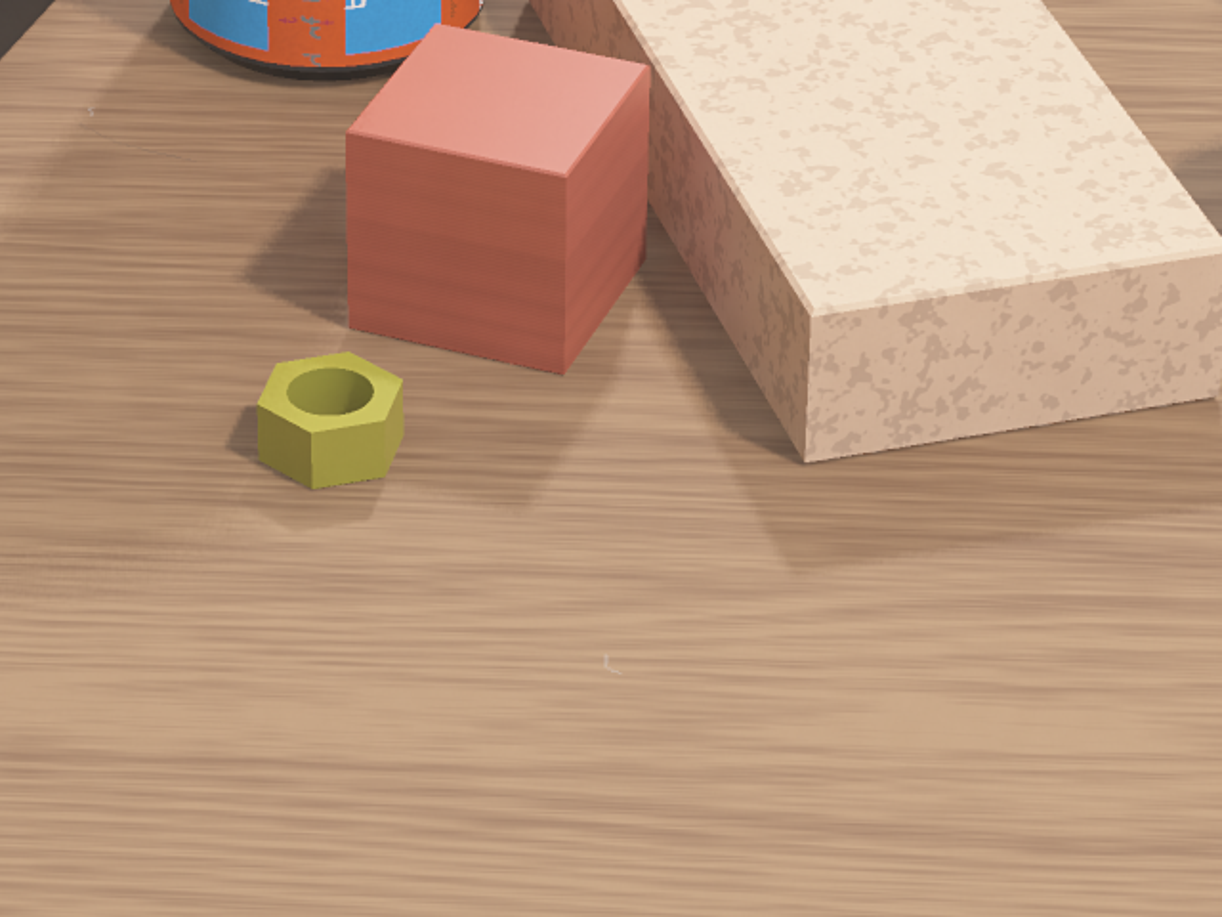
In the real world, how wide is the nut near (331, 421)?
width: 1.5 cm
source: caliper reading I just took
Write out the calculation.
Real size = 1.5 cm (given)
No estimate is needed, so the answer is 1.5 cm.
